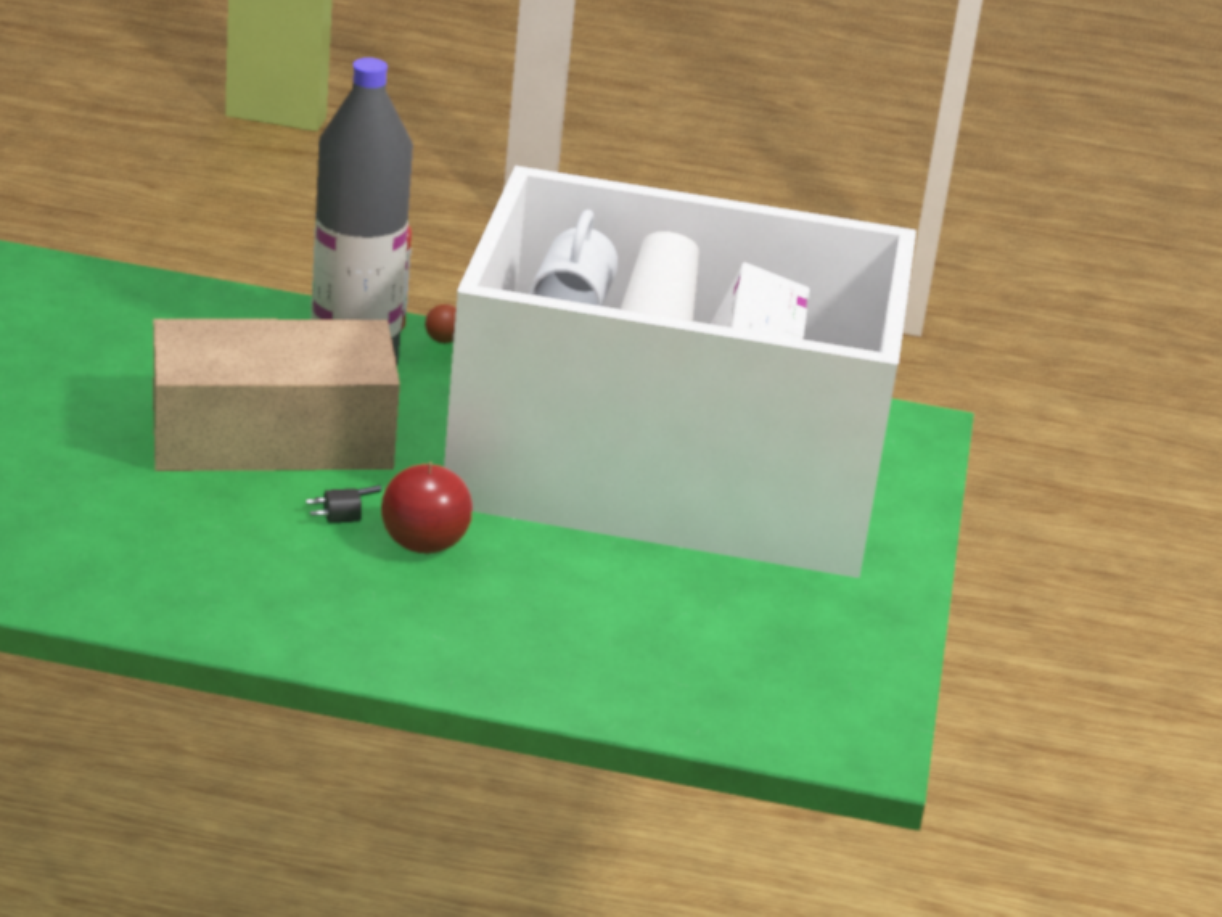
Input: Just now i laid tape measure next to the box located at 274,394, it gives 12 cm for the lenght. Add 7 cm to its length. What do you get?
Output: 19 cm.
